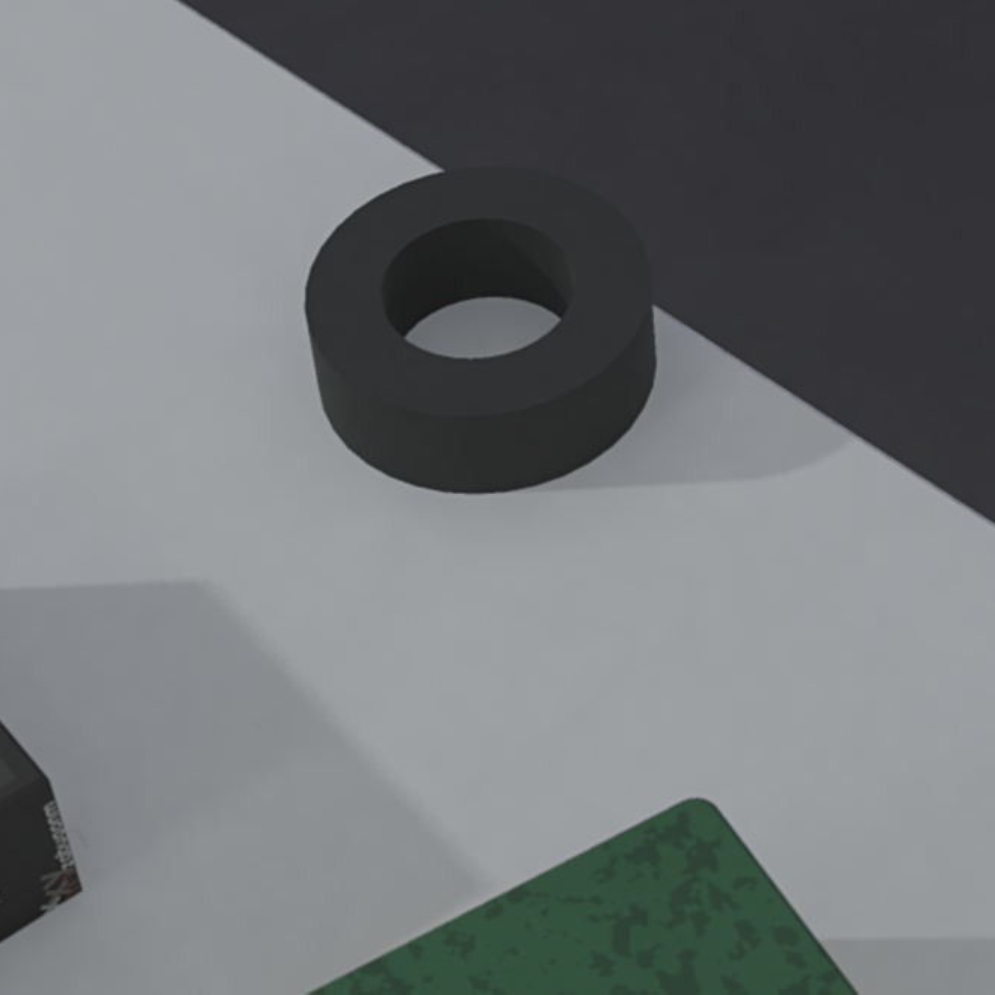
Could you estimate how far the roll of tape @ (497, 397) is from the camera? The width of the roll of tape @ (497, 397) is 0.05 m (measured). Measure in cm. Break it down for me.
Real span = 5.0 cm (given)
Edges: (310, 342), (652, 318)
Apparent span = √((652 − 310)² + (342 − 318)²) = 343 px
Focal length ≈ 3440 px
Distance = focal length × real span / apparent span = 3440 × 5.0 / 343 = 50.1 cm
